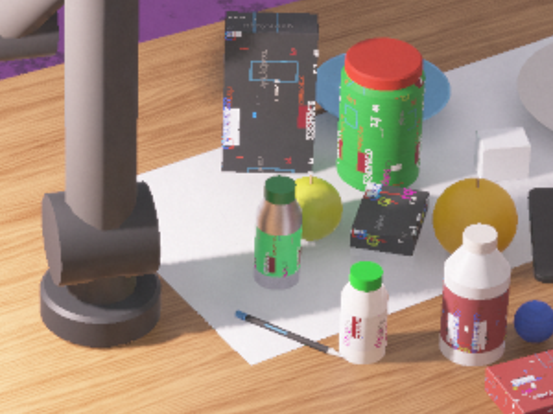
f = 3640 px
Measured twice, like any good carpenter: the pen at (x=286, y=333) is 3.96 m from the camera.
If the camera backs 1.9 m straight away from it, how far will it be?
That comes to 5.86 m.
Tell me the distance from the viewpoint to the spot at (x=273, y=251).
Depth: 4 m.
